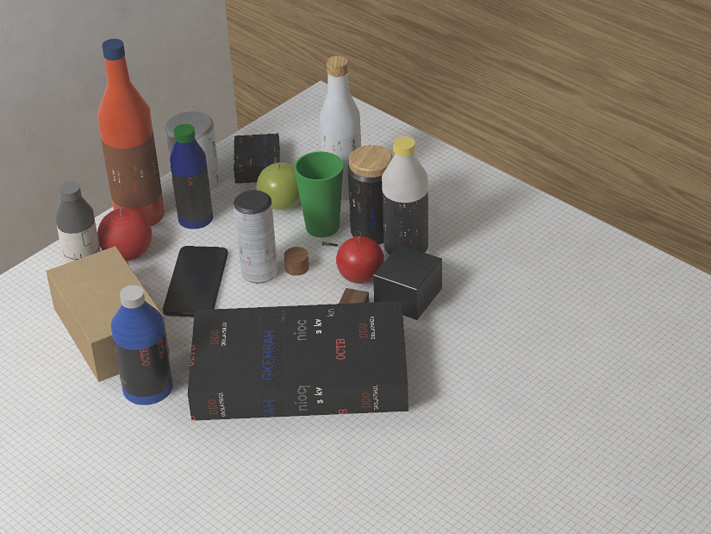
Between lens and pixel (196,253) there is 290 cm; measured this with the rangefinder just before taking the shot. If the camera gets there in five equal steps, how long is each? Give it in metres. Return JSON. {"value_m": 0.58}
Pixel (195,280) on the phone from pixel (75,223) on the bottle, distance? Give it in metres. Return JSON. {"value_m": 0.24}
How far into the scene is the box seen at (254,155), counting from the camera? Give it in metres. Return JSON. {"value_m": 3.08}
